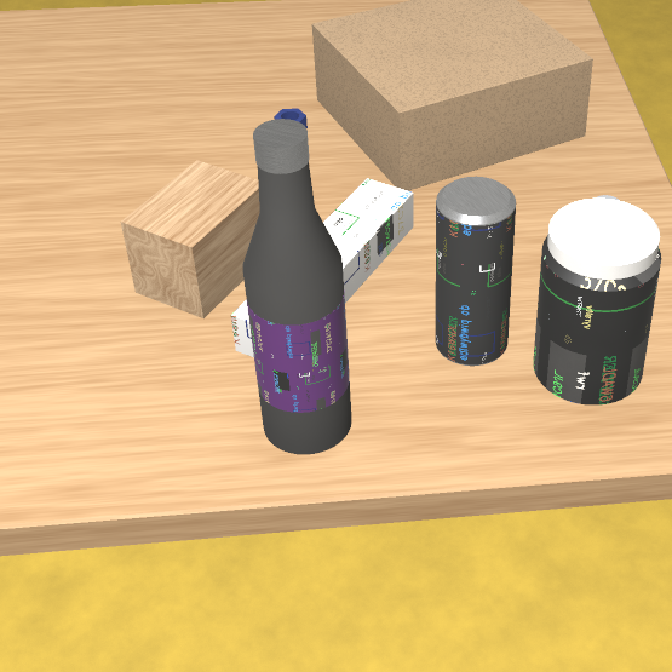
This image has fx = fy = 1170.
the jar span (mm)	142
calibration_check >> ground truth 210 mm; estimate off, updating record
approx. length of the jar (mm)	210
